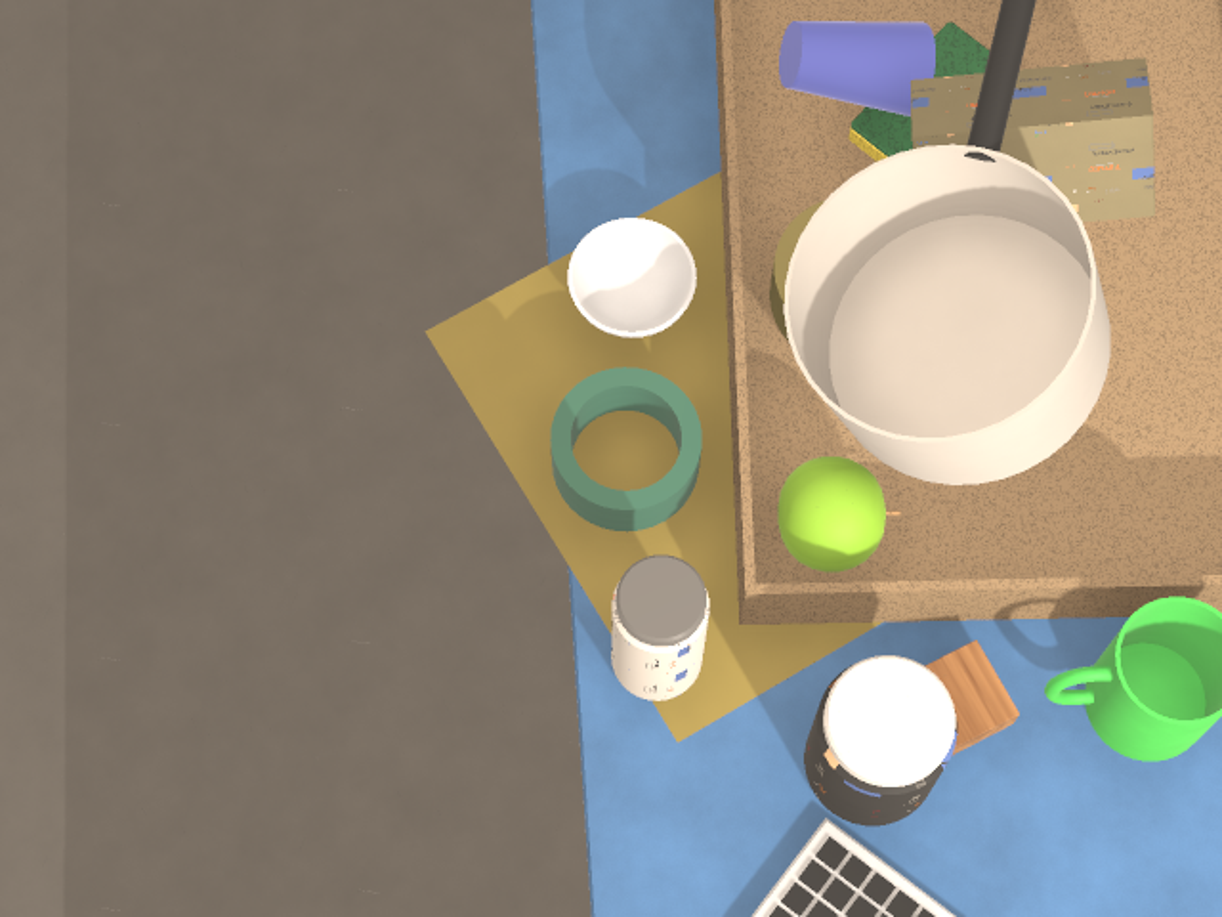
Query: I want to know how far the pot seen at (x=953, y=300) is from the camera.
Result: 5.5 ft
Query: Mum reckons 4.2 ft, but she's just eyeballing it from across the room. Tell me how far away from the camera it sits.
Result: 5.5 ft
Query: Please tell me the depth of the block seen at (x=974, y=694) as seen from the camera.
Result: 5.4 ft
